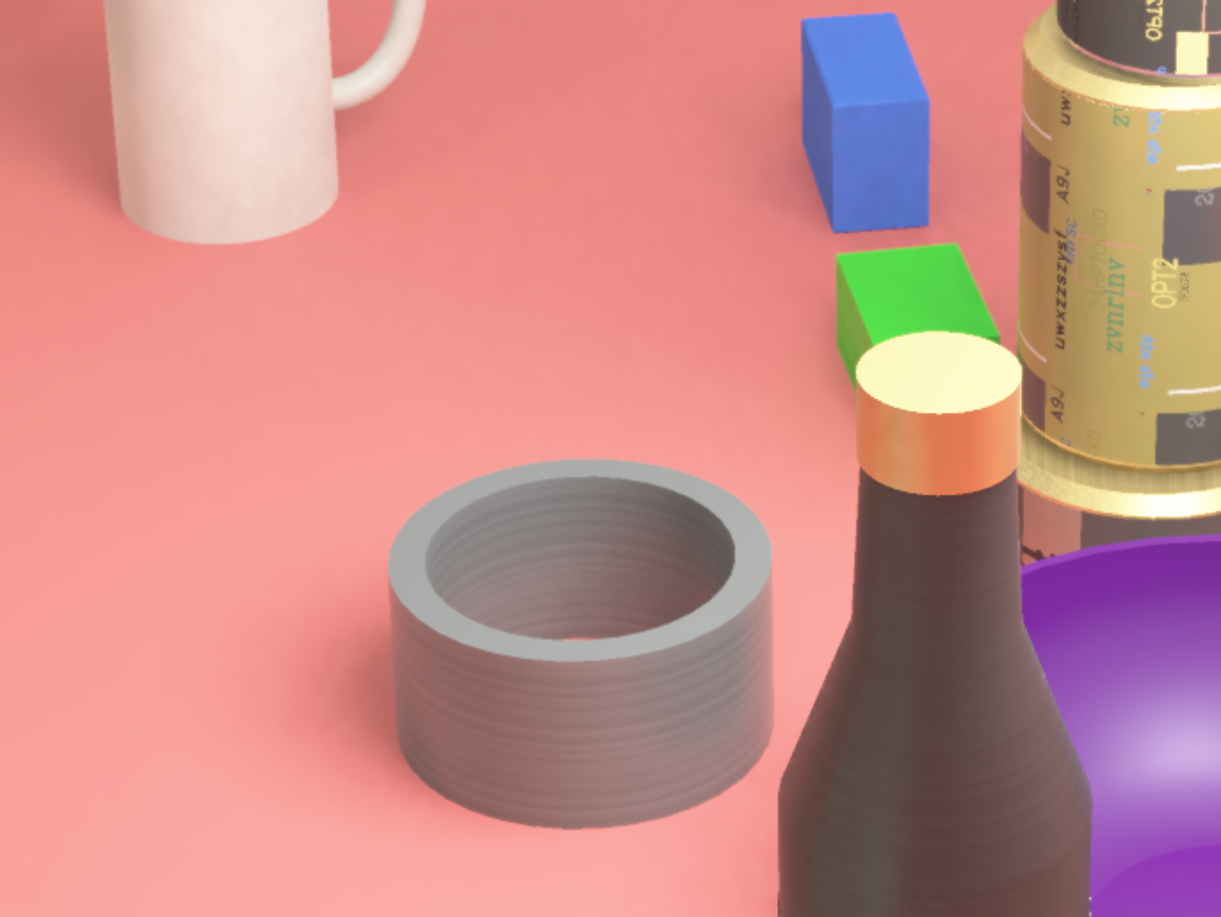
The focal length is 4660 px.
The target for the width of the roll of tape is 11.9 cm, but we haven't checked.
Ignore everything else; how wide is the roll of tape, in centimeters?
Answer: 9.2 cm.
